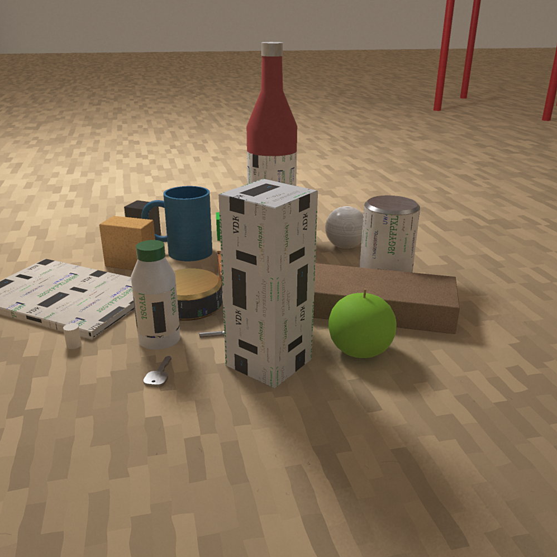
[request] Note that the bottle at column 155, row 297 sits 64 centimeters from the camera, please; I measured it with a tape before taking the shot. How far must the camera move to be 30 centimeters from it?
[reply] 34 centimeters
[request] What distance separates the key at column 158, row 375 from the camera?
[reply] 61.6 centimeters
